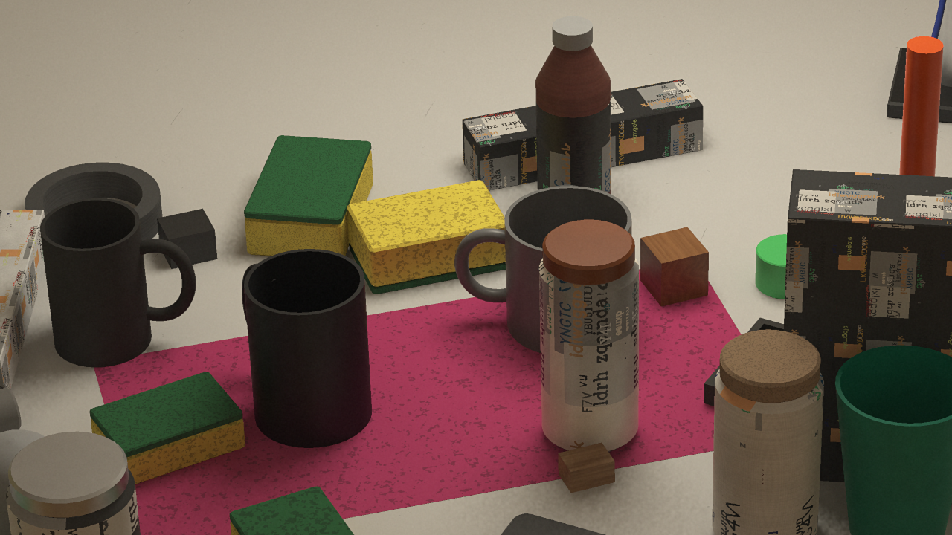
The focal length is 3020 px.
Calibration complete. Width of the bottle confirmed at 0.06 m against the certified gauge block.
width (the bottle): 0.06 m
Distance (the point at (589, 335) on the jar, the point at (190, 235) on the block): 0.43 m
